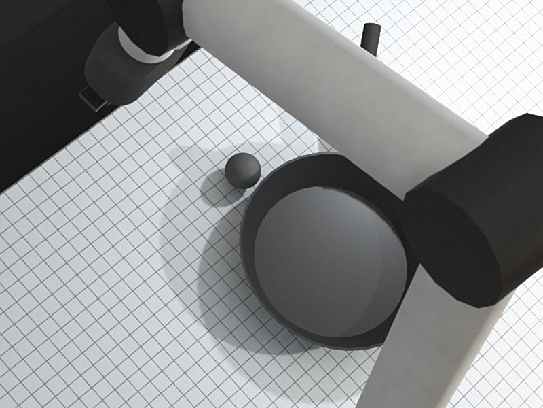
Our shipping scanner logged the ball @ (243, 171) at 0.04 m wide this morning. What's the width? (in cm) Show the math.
Physical size: about 4.0 cm (given)
So the width is 4.0 cm.
